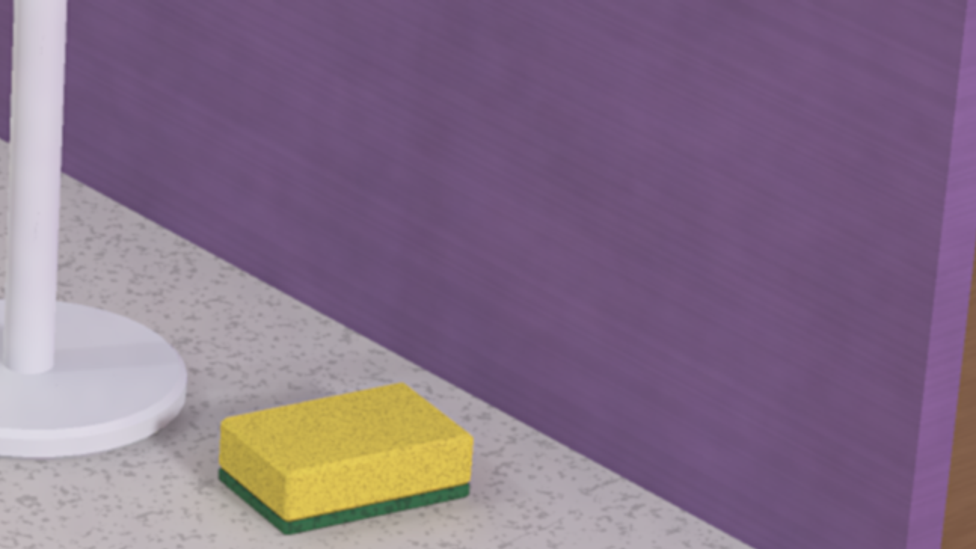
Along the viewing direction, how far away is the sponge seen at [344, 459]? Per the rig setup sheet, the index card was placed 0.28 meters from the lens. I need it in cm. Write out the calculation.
Actual size ≈ 10.3 cm
Edges: (222, 483), (468, 433)
Apparent size = √((468 − 222)² + (483 − 433)²) = 251 px
Focal length ≈ 5840 px
Depth = focal length × actual size ÷ apparent size = 5840 × 10.3 ÷ 251 = 239.6 cm
